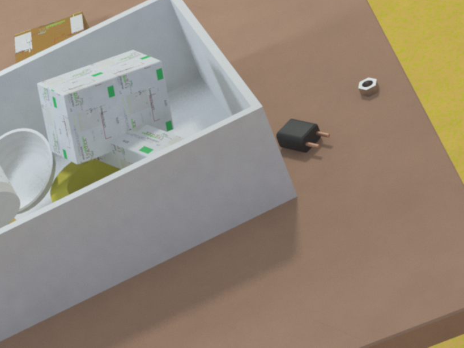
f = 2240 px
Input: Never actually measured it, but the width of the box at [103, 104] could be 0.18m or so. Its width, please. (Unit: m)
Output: 0.09m
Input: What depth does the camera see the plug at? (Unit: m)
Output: 2.39m
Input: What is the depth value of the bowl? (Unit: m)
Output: 2.48m
